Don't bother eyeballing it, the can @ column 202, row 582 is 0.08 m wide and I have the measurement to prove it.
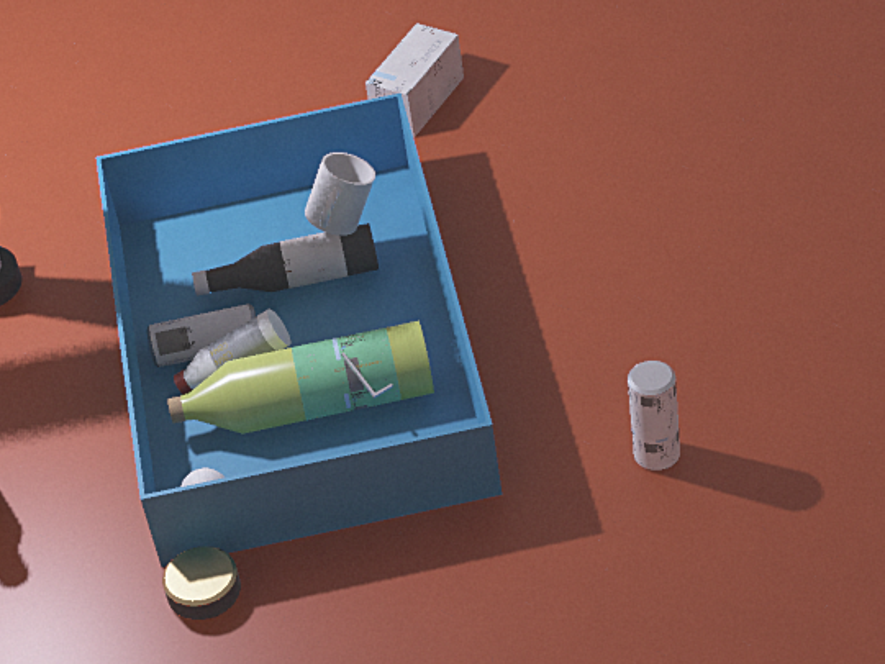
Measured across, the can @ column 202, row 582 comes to 0.08 m.
